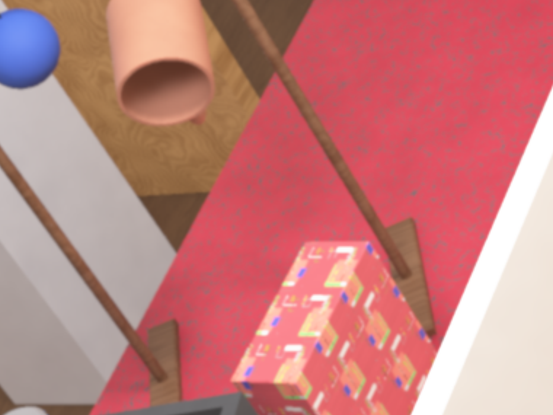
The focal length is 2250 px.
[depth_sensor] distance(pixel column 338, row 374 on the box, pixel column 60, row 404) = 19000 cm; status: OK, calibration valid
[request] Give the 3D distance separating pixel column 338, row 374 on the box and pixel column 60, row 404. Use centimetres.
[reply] I think there's been a mix-up: it looks like 162 cm, not 19000 cm.
